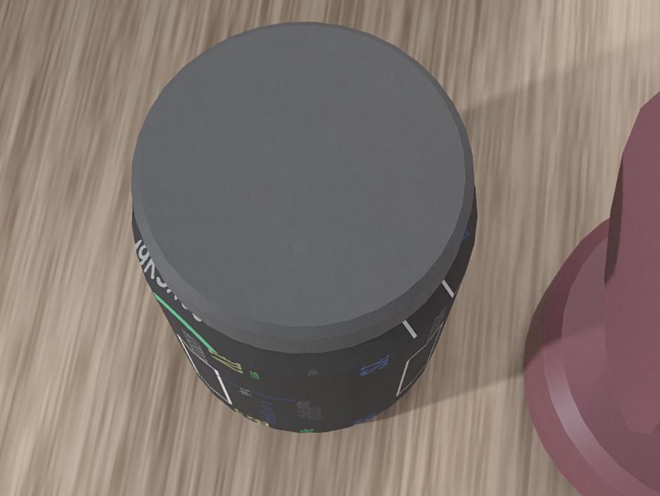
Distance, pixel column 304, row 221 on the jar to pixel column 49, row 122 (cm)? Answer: 14.1 centimeters
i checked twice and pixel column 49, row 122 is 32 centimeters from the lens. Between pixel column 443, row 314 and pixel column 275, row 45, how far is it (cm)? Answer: 6.6 centimeters
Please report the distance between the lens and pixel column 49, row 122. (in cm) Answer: 32 centimeters
